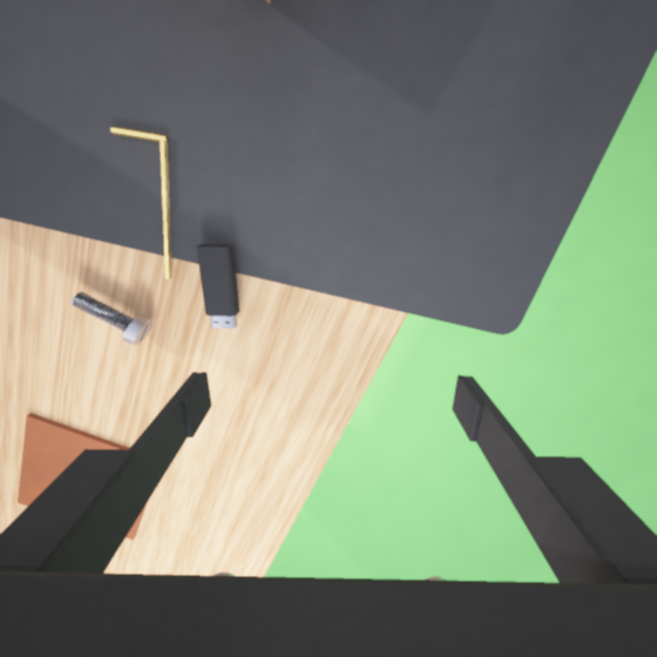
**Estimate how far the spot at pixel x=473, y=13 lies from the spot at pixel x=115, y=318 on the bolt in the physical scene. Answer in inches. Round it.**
9

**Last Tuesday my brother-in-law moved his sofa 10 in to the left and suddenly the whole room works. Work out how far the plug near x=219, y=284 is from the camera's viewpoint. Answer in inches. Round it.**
7

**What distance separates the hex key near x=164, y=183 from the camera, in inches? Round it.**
7

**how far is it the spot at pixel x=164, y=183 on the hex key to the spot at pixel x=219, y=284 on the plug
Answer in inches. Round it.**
2

